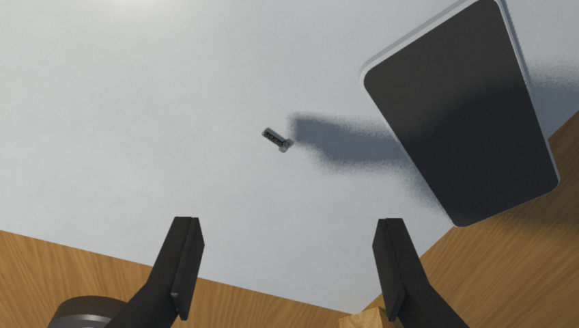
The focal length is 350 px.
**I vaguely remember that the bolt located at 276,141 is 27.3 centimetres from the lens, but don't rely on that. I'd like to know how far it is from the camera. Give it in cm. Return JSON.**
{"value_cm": 21.4}

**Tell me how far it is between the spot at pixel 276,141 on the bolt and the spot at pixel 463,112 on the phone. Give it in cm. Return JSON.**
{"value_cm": 10.9}

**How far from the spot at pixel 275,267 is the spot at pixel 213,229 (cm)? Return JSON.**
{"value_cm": 6.7}

